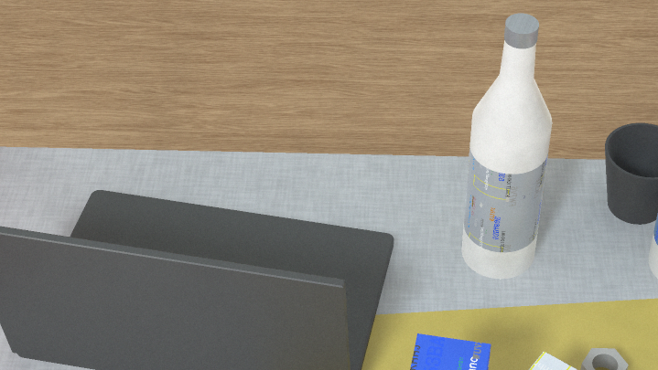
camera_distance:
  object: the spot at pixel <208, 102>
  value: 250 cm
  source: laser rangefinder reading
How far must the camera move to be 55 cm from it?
195 cm.

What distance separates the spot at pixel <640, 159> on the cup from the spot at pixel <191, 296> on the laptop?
54.7 cm.

